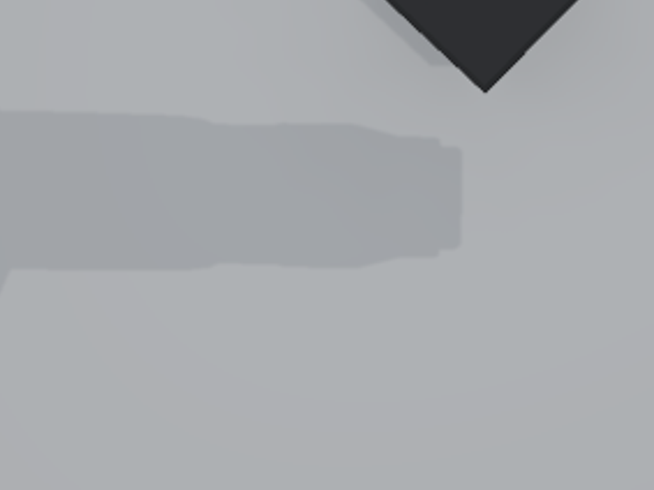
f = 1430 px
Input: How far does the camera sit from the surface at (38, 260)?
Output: 10.5 inches
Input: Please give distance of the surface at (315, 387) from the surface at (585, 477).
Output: 2.1 inches
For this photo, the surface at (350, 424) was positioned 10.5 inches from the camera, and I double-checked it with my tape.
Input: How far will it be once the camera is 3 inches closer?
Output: 7.5 inches
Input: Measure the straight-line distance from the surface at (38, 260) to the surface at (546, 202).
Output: 3.7 inches
